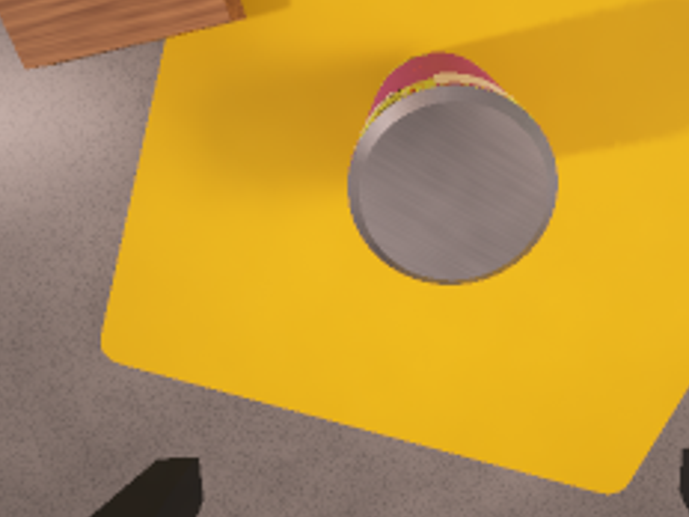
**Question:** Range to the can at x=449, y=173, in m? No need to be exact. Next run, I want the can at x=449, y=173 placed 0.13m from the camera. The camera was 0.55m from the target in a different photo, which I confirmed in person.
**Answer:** 0.16m.

